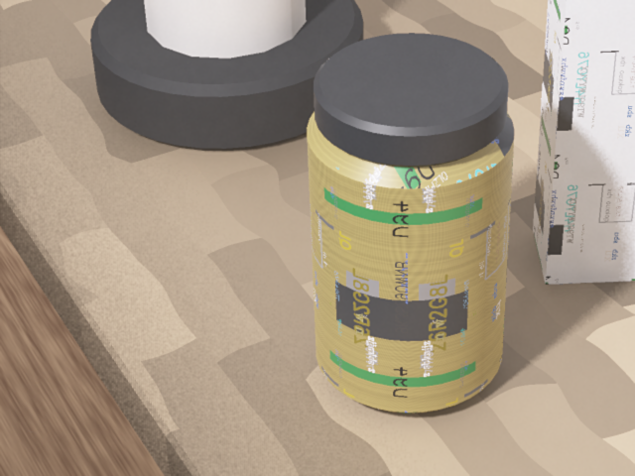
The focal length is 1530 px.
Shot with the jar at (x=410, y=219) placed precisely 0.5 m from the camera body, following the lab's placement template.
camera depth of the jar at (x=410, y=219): 0.5 m
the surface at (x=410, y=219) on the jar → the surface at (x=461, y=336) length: 0.058 m
